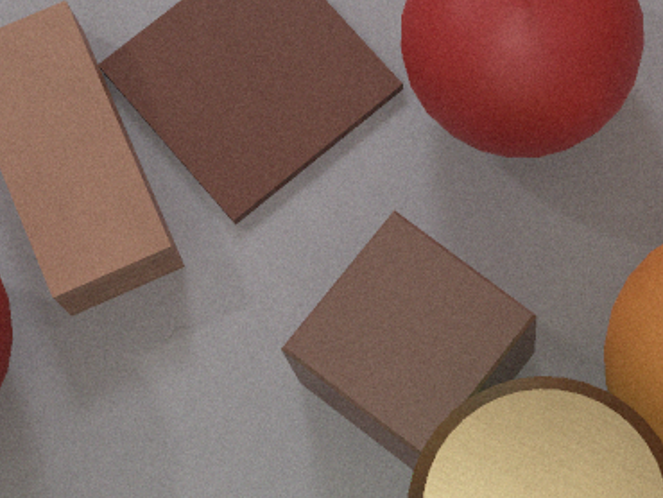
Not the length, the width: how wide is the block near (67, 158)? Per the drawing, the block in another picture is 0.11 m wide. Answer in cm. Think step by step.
Distance from the camera ≈ 54.6 cm
Endpoints: (6, 184), (126, 132)
Span in pixels = √((126 - 6)² + (184 - 132)²) = 131 px
Focal length ≈ 1770 px
Physical span = distance from the camera · span in pixels / focal length = 54.6 · 131 / 1770 = 4.0 cm
